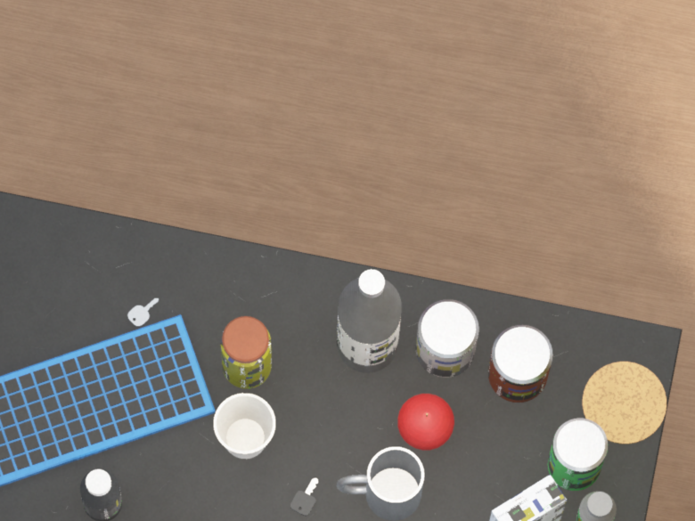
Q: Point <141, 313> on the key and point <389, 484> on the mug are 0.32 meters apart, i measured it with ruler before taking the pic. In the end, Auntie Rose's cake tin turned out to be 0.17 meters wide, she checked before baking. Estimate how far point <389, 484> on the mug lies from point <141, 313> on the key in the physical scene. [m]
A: 0.32
